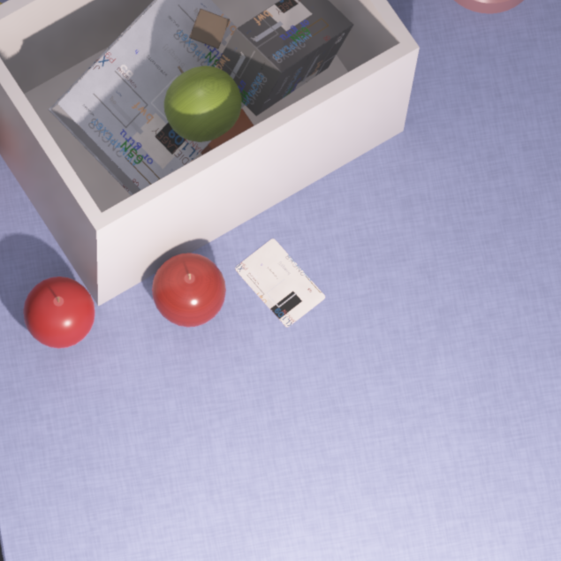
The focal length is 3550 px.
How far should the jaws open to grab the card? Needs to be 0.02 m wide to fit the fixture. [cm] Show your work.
Distance from the camera ≈ 372.3 cm
Edges: (262, 298), (298, 266)
Apparent size = sqrt((298 - 262)^2 + (298 - 266)^2) = 48 px
Actual size = distance from the camera * apparent size / focal length = 372.3 * 48 / 3550 = 5.0 cm
